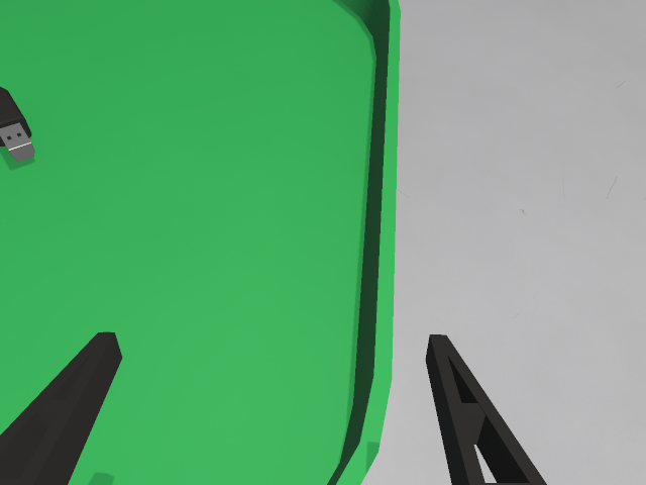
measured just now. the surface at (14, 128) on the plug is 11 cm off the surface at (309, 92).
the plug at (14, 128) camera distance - 16.4 cm.
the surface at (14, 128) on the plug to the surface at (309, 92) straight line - 11 cm.
